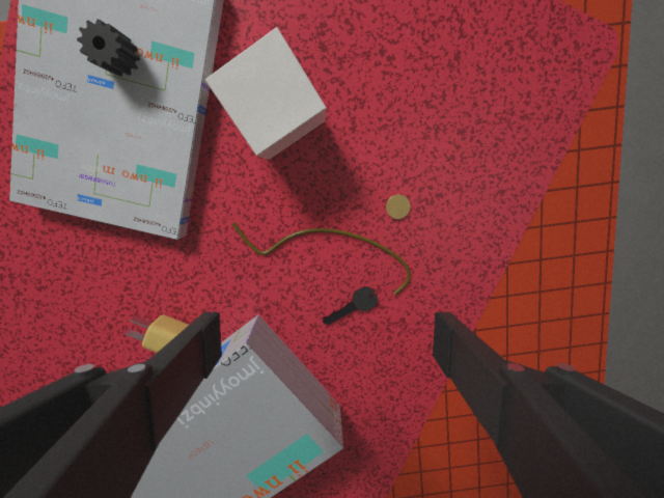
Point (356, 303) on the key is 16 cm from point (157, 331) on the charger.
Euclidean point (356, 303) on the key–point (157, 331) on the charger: 16 cm
